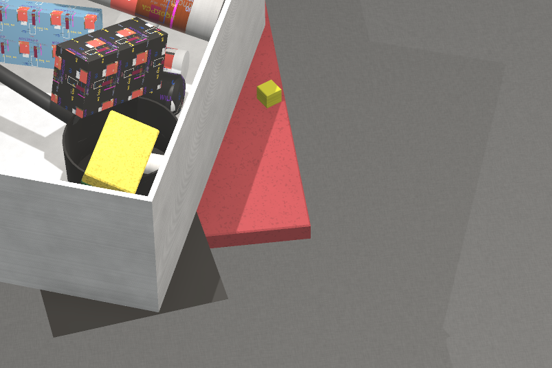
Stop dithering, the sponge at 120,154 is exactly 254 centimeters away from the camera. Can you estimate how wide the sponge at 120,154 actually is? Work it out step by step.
Depth: about 254.0 cm (your figure)
Opposite edges: (96, 146), (145, 167)
Span in pixels = sqrt((145 - 96)^2 + (167 - 146)^2) = 53 px
Focal length: about 2000 px
Real span = depth * span in pixels / focal length = 254.0 * 53 / 2000 = 6.7 cm
